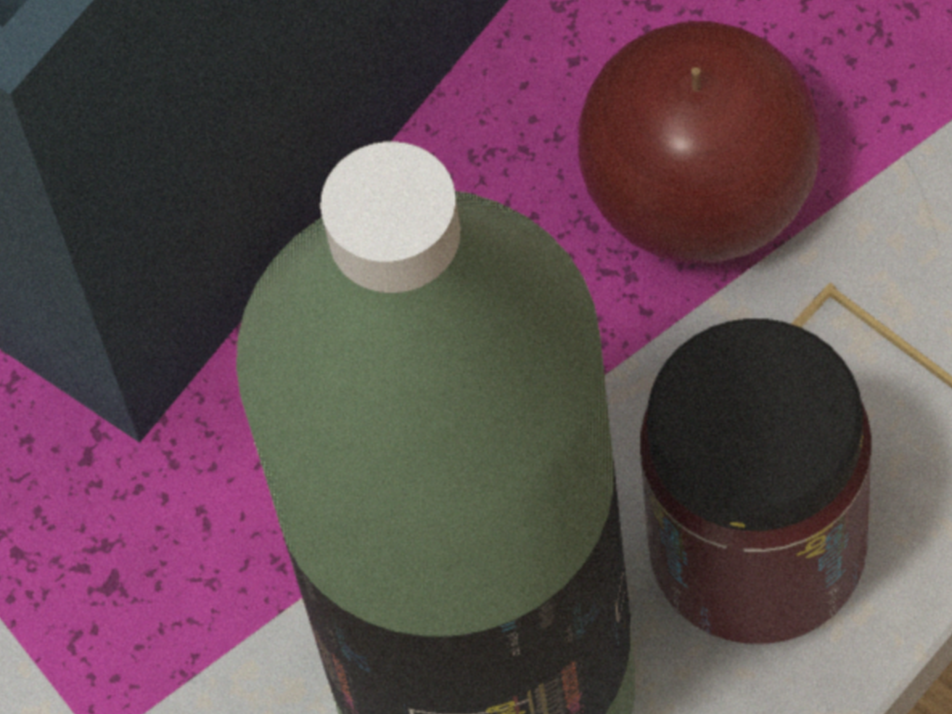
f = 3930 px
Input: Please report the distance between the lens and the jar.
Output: 1.075m
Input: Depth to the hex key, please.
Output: 1.198m
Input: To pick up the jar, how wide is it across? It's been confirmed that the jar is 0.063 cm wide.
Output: 0.063 cm can't be right. It looks like about 0.063m.
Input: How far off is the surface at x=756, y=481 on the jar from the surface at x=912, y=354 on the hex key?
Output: 0.136m
